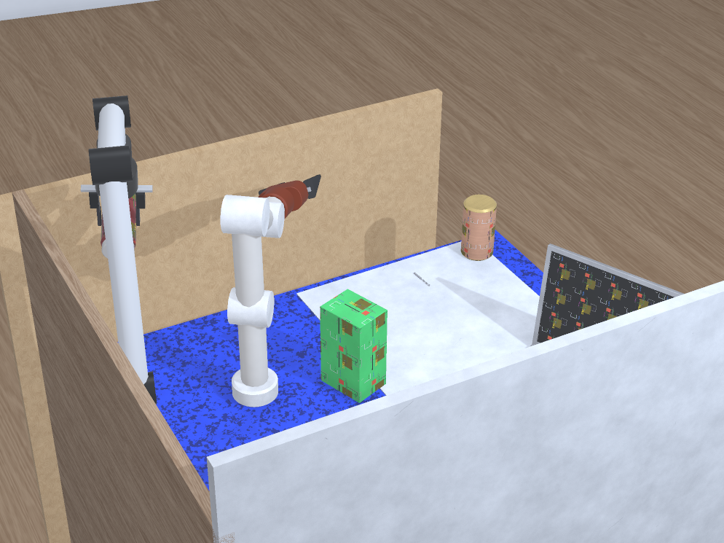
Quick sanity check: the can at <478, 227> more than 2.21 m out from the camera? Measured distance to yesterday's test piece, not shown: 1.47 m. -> yes
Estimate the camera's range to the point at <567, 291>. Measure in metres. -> 2.38 m
